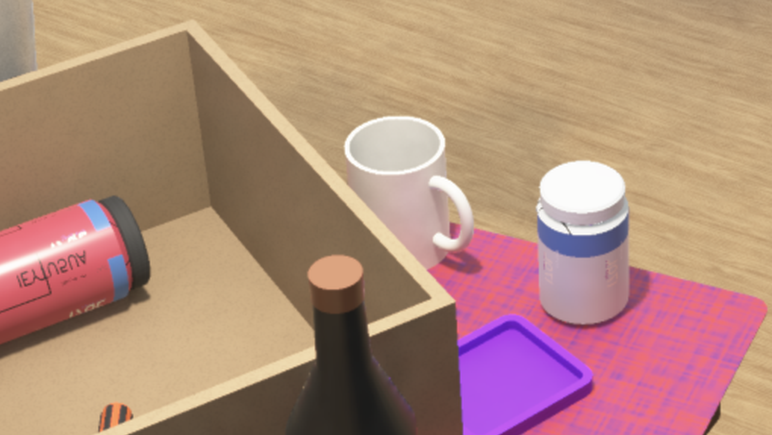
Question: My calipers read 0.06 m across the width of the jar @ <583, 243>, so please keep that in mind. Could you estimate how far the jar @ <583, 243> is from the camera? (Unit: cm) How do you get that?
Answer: Physical size ≈ 6.0 cm (as stated)
Edge pixels: (538, 242), (627, 242)
Size in pixels = 627 - 538 = 89 px
Focal length ≈ 2190 px
Depth = focal length · physical size / size in pixels = 2190 · 6.0 / 89 = 147.6 cm
